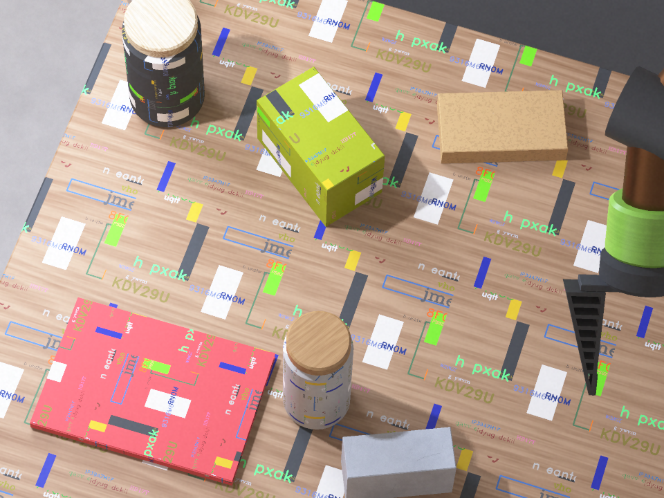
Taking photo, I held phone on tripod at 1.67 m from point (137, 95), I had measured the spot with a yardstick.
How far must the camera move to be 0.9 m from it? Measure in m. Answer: 0.77 m
